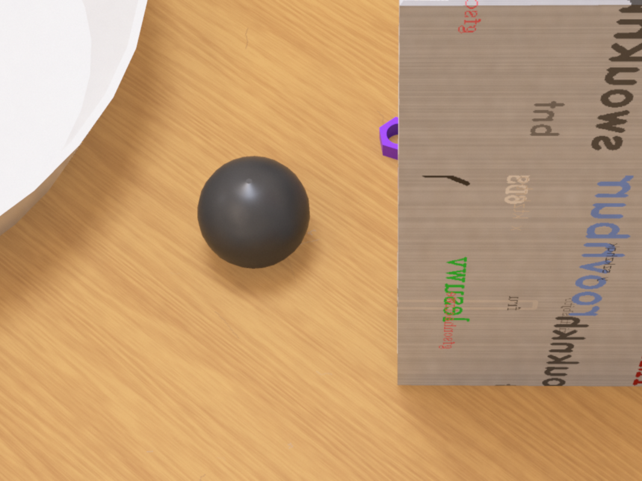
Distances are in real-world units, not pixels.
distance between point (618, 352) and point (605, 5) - 16.1 cm
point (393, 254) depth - 48.1 cm
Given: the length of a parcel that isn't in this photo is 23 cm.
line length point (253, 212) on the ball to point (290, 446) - 7.4 cm
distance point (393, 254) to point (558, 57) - 17.8 cm
